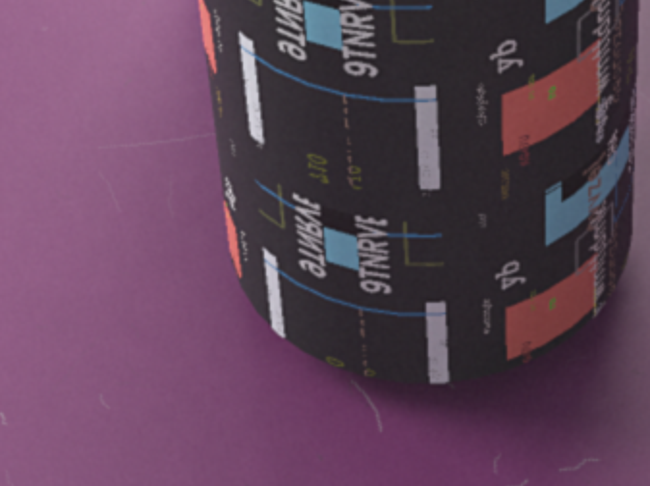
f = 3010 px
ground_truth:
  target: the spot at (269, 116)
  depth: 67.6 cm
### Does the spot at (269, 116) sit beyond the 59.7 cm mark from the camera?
yes

